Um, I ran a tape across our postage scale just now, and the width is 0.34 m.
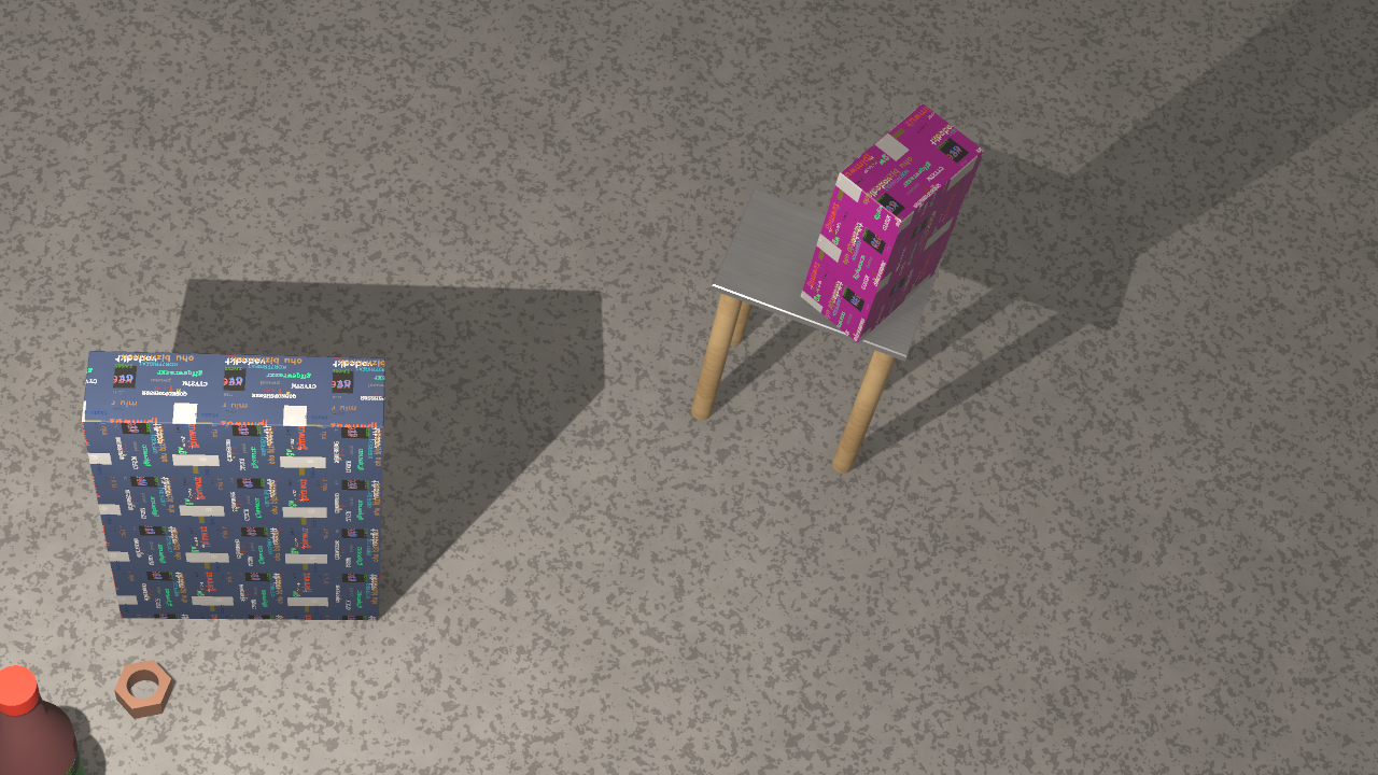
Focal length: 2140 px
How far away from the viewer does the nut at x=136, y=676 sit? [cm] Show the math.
Real span ≈ 4.4 cm
Opposite edges: (115, 694), (171, 684)
Span in pixels = √((171 − 115)² + (694 − 684)²) = 57 px
Depth = focal length × real span ÷ span in pixels = 2140 × 4.4 ÷ 57 = 165.2 cm
